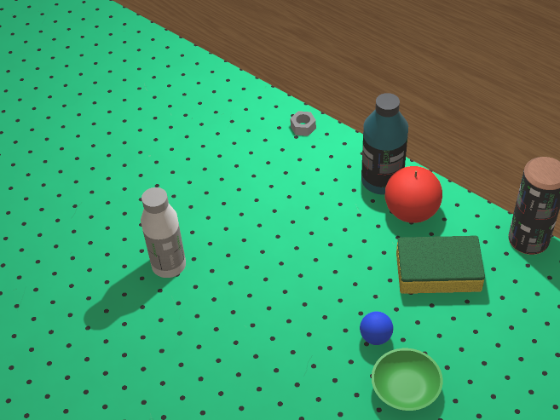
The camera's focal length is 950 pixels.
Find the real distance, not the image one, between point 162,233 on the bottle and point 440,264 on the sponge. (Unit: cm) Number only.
34.1

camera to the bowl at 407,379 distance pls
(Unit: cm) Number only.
109.2

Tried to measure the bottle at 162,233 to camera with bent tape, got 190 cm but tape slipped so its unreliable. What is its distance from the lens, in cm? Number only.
113.8

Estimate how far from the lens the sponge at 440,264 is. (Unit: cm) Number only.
116.2

